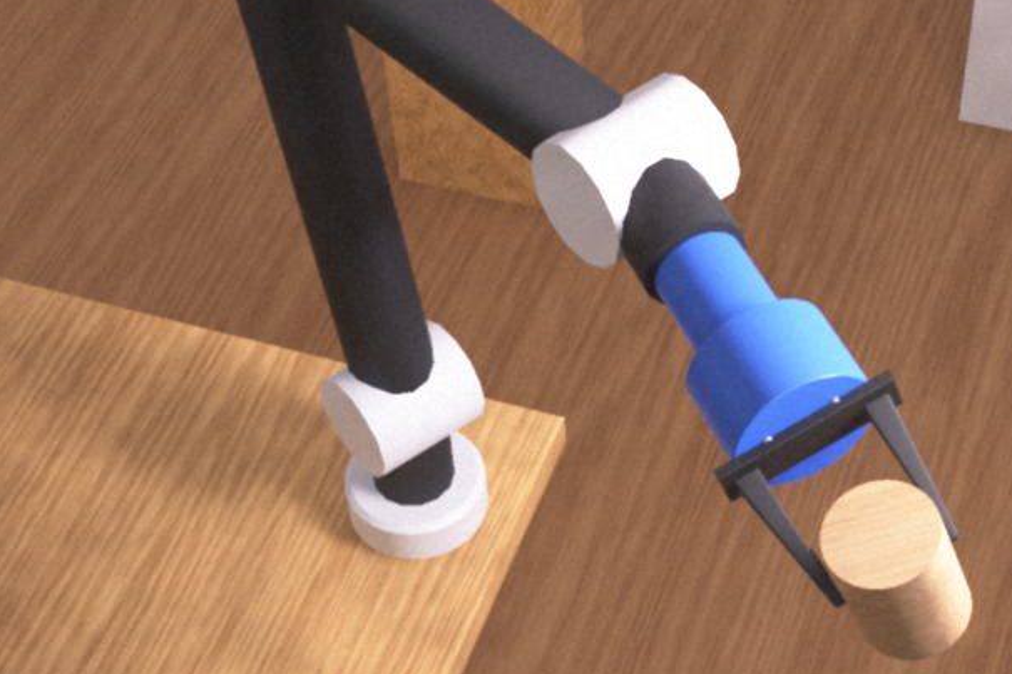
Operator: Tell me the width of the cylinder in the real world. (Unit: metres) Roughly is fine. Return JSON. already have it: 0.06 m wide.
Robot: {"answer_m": 0.06}
